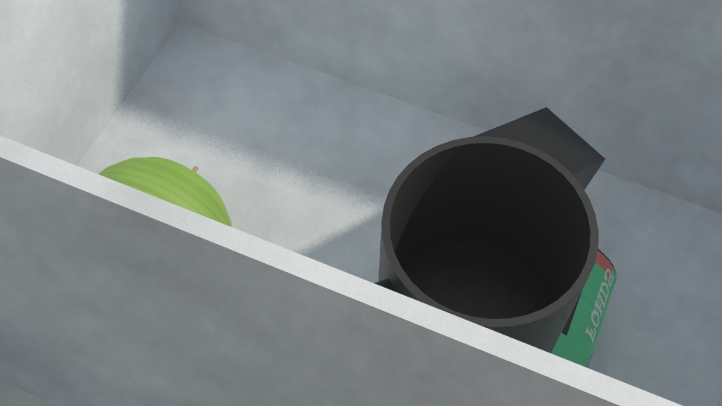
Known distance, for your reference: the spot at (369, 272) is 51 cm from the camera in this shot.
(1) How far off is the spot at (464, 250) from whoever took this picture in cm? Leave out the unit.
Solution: 43.7
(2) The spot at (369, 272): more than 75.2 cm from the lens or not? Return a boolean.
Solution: False
